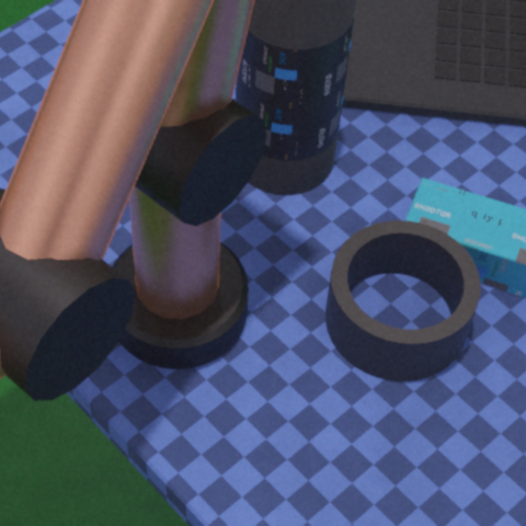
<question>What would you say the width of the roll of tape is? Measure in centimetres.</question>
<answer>Approximately 9.3 centimeters.</answer>
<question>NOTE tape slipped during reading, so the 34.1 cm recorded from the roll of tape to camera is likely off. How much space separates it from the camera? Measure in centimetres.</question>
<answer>Approximately 85.2 centimeters.</answer>
